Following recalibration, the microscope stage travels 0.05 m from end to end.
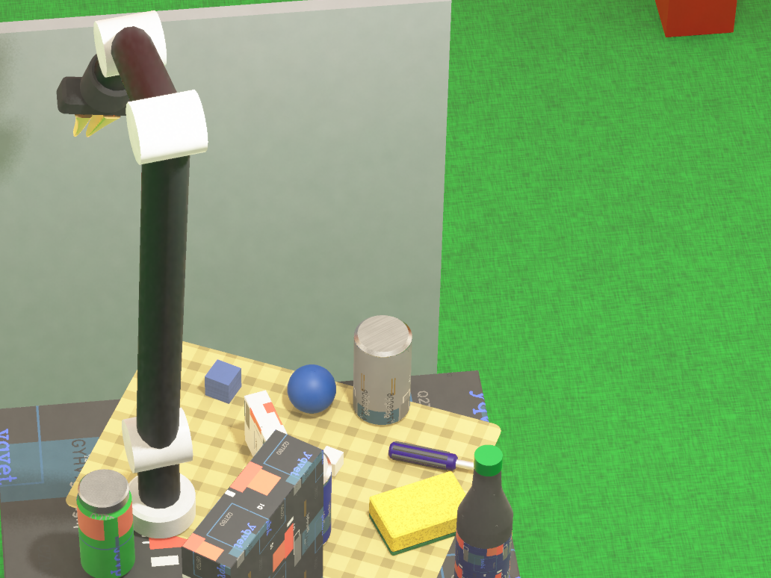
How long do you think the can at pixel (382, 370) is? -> 0.13 m.
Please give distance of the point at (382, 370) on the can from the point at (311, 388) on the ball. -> 0.09 m.
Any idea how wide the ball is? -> 0.06 m.
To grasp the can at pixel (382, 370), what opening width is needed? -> 0.06 m.
